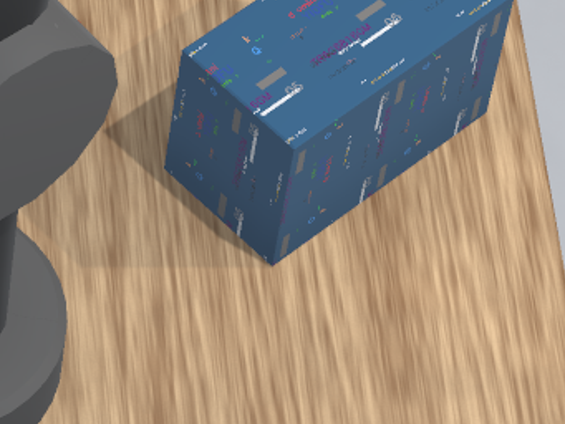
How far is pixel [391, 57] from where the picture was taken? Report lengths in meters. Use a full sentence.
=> Seen from the camera, pixel [391, 57] lies at a depth of 1.75 meters.
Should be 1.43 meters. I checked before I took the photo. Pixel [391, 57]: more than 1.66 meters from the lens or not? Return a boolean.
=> false
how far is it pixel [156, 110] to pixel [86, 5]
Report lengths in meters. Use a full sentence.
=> A straight line from pixel [156, 110] to pixel [86, 5] would be 0.05 meters long.
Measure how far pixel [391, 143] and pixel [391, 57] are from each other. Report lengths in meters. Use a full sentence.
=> A straight line from pixel [391, 143] to pixel [391, 57] would be 0.04 meters long.
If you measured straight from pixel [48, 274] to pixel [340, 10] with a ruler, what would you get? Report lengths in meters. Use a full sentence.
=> The 3D distance between pixel [48, 274] and pixel [340, 10] comes to 0.13 meters.
